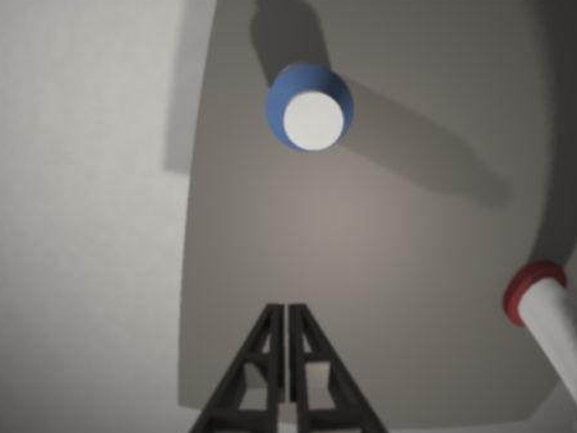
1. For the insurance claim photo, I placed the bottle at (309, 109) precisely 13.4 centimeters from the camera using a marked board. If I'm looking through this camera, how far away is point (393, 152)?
24.1 centimeters
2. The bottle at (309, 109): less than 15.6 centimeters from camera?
yes
